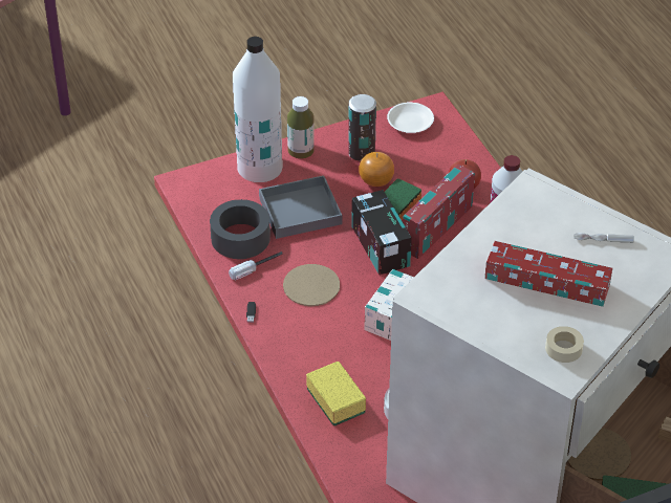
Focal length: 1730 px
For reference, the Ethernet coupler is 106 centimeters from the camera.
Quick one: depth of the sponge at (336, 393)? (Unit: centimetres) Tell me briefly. That's 293 centimeters.
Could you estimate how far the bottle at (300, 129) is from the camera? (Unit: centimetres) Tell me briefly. Approximately 335 centimeters.
